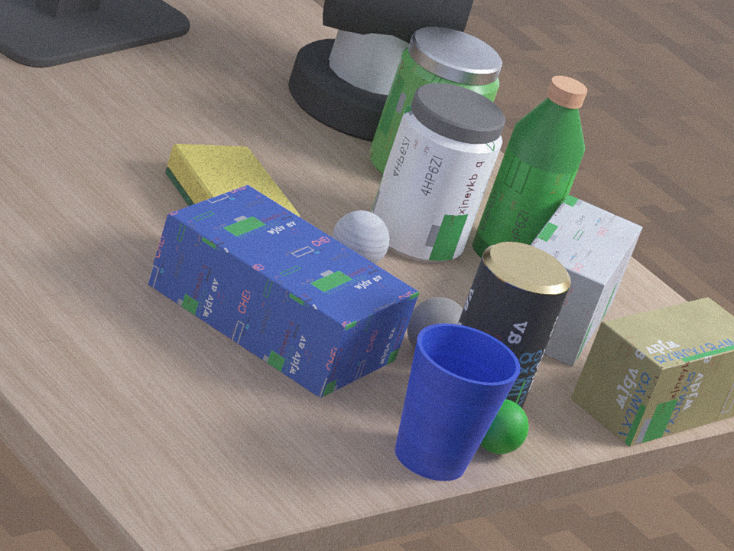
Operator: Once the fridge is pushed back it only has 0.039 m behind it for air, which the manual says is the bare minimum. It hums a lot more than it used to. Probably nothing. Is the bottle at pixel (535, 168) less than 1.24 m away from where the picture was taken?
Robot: no
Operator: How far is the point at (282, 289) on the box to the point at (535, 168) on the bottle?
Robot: 0.31 m
